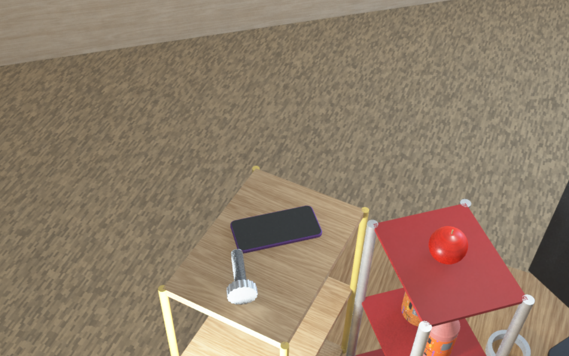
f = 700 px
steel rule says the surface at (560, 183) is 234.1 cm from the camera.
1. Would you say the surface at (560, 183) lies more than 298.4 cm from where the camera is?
no
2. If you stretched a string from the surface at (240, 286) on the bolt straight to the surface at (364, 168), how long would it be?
Straight line: 161.4 cm.
